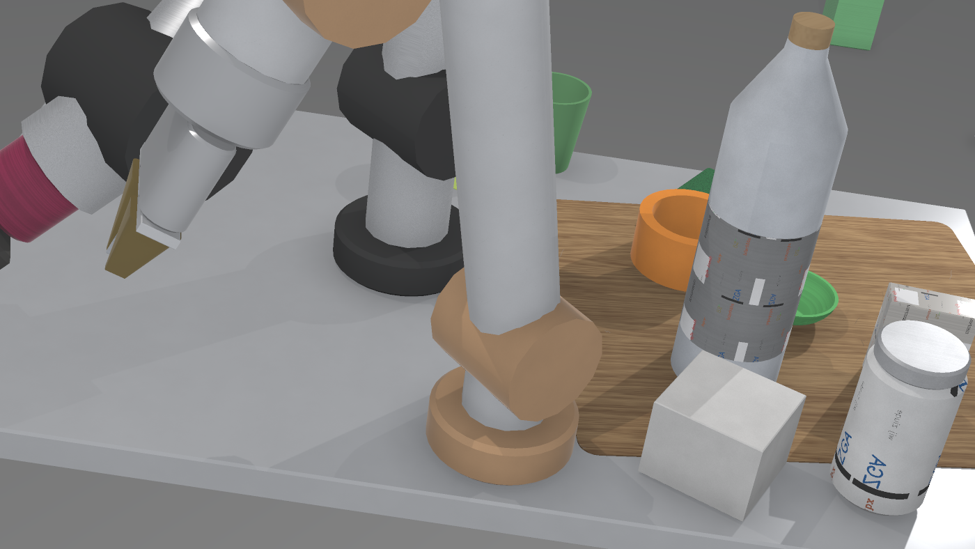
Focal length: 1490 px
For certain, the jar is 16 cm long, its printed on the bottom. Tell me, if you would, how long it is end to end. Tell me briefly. It's 16 cm, as stated.
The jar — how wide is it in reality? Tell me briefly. 7.8 cm
